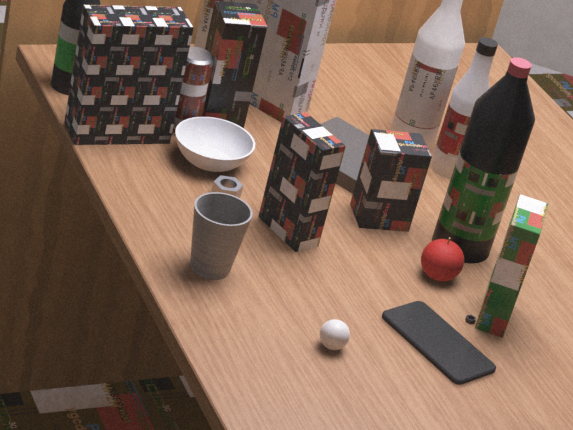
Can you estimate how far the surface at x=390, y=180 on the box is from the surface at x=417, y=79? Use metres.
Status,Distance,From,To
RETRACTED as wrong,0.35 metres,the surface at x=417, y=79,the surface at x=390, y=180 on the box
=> Roughly 0.28 metres in a straight line.
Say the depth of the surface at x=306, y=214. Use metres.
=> About 2.24 metres from the camera.
